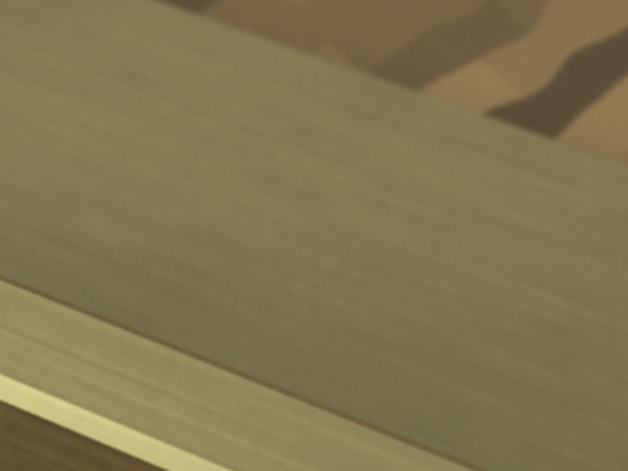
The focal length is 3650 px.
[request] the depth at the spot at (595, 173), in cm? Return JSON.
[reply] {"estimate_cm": 57.2}
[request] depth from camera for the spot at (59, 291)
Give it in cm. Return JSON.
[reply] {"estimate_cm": 55.2}
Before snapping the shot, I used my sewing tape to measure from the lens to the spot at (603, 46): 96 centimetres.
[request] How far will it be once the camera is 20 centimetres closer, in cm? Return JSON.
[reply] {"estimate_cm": 76}
